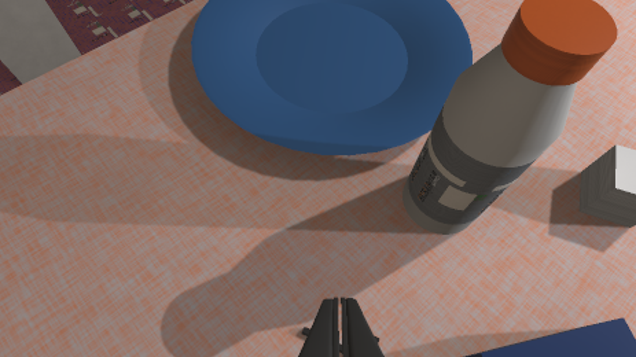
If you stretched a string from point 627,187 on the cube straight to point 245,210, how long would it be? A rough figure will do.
21 centimetres
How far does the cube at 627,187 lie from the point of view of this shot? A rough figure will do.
20 centimetres
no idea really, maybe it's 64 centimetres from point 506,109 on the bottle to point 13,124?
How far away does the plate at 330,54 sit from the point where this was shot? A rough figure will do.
28 centimetres
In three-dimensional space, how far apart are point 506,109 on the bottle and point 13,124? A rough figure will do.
29 centimetres
